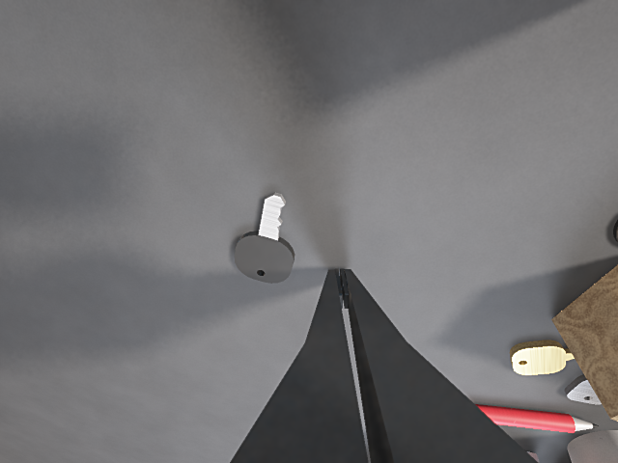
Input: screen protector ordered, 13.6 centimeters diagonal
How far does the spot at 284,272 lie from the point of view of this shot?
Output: 14.9 centimeters
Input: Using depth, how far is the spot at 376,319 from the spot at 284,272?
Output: 6.1 centimeters
